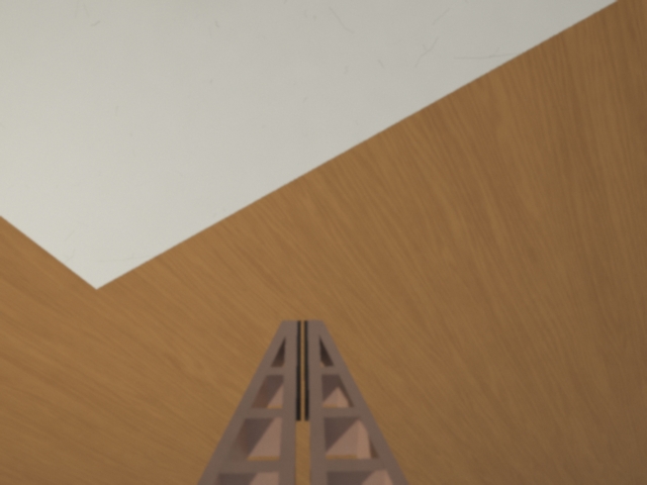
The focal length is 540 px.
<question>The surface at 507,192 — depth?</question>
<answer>131.9 centimeters.</answer>
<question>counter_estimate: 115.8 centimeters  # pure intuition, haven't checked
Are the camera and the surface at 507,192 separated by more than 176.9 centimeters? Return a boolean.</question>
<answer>False</answer>
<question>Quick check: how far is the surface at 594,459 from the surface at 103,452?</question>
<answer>200.8 centimeters.</answer>
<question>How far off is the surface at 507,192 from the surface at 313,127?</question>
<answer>99.1 centimeters.</answer>
